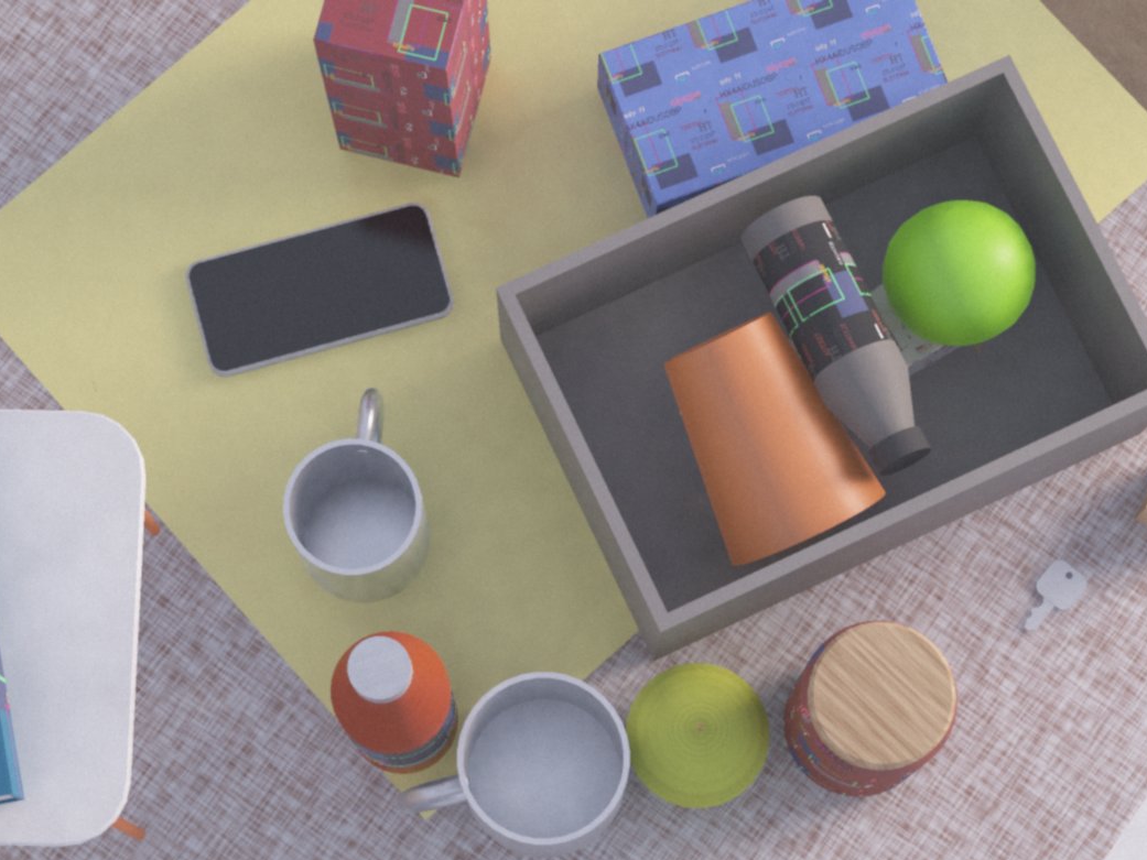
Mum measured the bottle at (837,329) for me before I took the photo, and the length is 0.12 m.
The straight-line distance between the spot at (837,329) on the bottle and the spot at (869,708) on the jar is 0.16 m.
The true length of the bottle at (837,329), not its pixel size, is 0.12 m.
